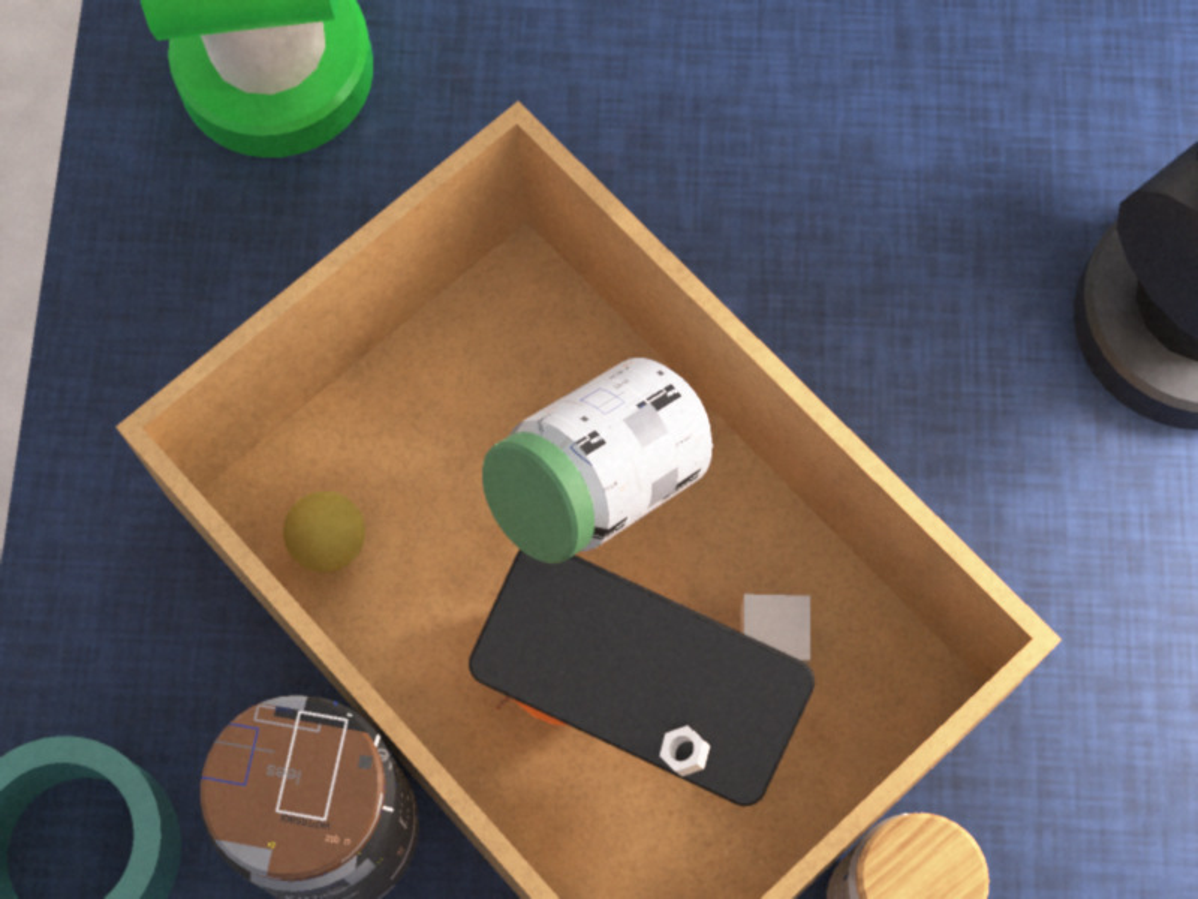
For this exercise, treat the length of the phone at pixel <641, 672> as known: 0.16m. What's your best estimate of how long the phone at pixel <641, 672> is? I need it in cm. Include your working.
Real size = 16.0 cm (from the question)
No estimate is needed, so the answer is 16.0 cm.
